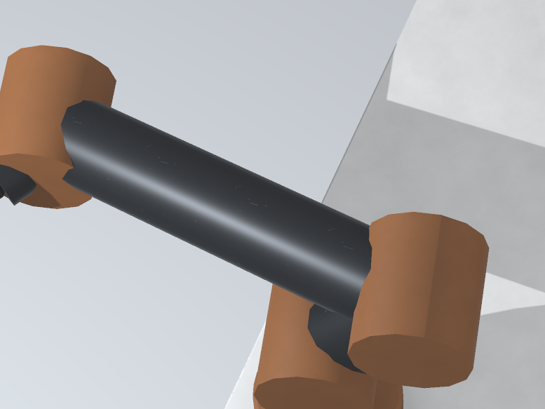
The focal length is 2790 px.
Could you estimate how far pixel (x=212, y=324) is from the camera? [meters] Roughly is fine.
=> 3.5
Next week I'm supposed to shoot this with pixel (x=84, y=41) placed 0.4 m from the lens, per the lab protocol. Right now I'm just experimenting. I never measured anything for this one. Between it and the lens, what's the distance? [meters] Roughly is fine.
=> 3.7
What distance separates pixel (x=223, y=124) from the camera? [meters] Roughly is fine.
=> 3.6
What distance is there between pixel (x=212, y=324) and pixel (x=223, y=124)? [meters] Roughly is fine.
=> 0.3
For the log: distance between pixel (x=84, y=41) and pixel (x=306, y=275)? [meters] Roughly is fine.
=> 1.3
